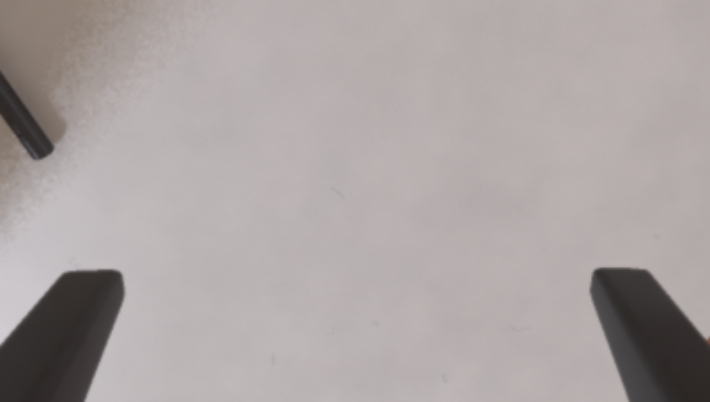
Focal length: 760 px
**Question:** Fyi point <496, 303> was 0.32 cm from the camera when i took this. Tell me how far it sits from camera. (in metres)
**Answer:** That 0.32 cm doesn't fit this picture. I'd estimate 0.32m.

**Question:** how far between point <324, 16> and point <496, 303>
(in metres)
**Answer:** around 0.14m

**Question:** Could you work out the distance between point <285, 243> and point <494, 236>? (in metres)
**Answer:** around 0.08m

